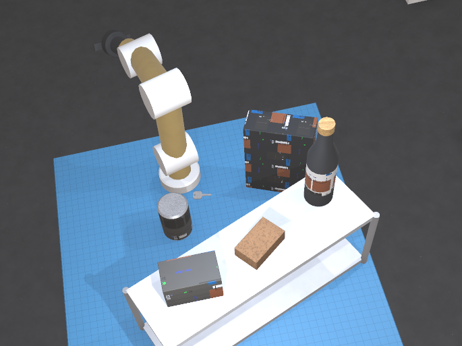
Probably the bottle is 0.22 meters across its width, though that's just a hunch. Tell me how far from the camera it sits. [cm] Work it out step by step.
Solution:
Real span ≈ 5.7 cm
Opposite edges: (307, 160), (337, 163)
Span in the image = sqrt((337 - 307)^2 + (163 - 160)^2) = 30 px
Focal length ≈ 640 px
Depth = focal length * real span / span in the image = 640 * 5.7 / 30 = 121.6 cm
